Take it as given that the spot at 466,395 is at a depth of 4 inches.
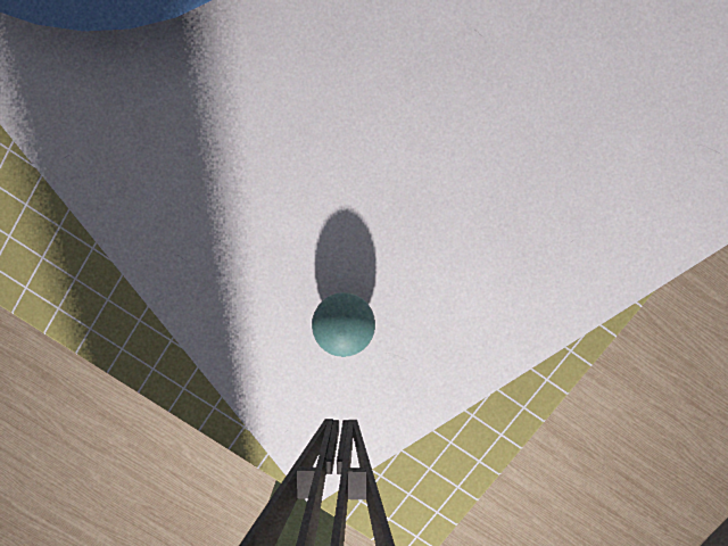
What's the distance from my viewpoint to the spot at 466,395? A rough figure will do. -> Based on your figure, 4 inches.
